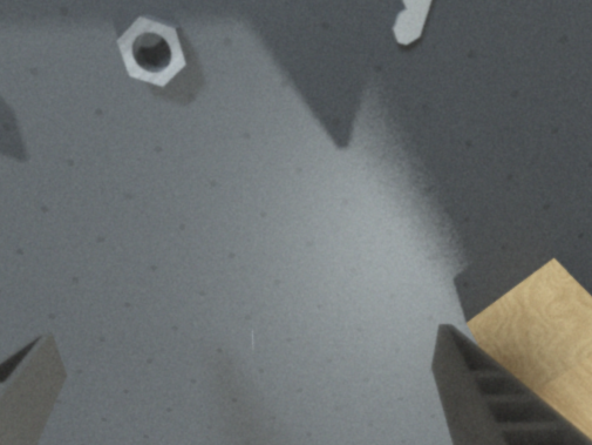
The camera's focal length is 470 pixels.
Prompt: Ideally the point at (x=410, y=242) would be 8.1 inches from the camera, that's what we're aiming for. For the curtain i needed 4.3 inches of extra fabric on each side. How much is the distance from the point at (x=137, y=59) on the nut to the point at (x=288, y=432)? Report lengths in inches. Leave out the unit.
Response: 6.6

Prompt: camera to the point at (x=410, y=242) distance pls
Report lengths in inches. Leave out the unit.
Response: 6.7

